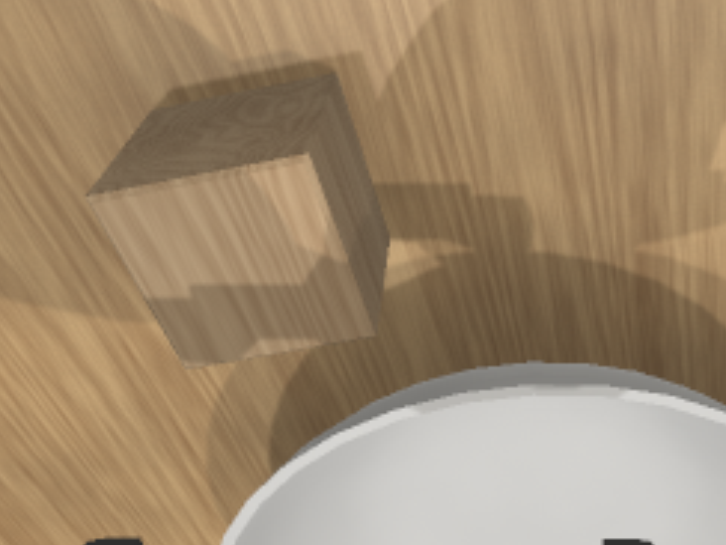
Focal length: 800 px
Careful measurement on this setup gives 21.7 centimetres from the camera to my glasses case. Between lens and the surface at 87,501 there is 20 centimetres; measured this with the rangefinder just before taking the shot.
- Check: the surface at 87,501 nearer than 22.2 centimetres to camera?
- Yep
